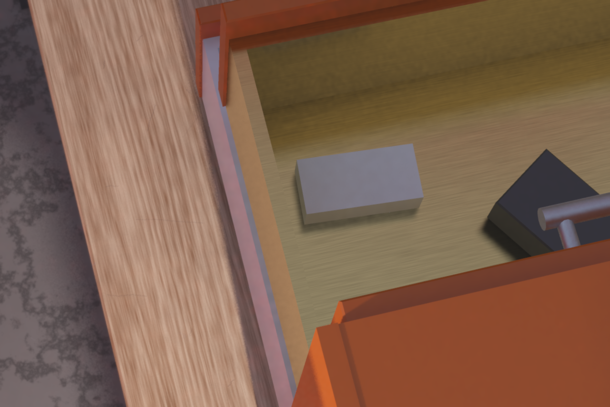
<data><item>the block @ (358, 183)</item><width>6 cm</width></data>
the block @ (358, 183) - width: 6 cm.
